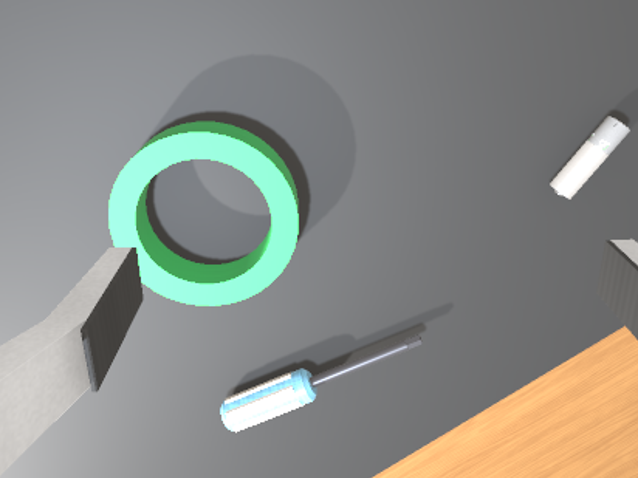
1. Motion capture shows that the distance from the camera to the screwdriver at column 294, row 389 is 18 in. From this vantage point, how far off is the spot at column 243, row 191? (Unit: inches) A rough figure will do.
16 in
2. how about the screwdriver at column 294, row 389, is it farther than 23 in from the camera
no
